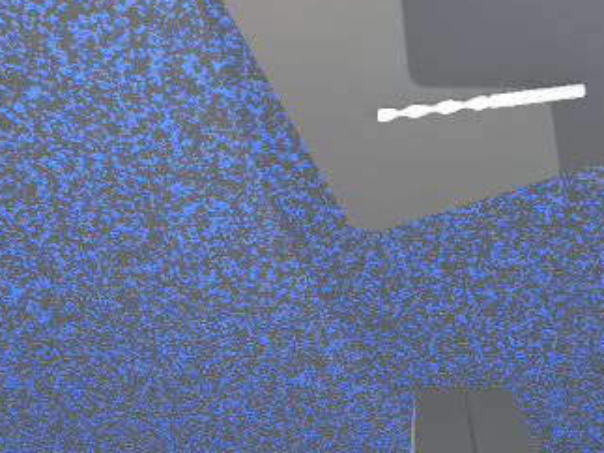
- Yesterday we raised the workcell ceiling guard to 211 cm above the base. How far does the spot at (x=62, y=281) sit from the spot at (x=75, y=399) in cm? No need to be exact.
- 45 cm
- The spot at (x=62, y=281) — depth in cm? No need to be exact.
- 137 cm
